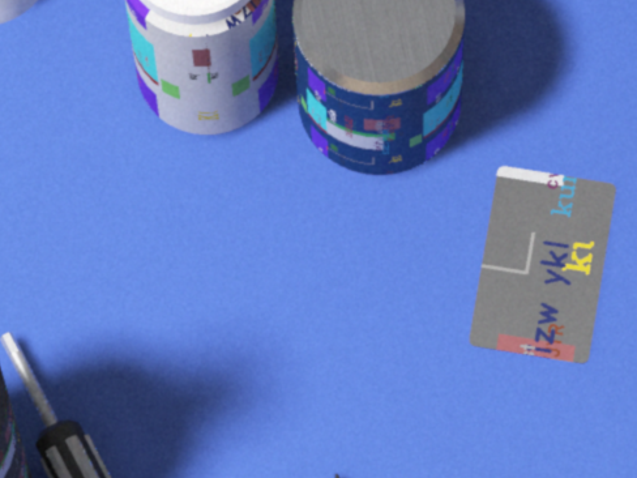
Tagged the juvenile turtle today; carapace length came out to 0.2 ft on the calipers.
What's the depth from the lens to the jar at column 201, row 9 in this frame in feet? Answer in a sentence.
Seen from the camera, the jar at column 201, row 9 lies at a depth of 6.1 ft.
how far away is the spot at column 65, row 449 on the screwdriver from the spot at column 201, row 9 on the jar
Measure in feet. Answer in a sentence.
Taking depth into account, the spot at column 201, row 9 on the jar and the spot at column 65, row 449 on the screwdriver are 0.7 ft apart.
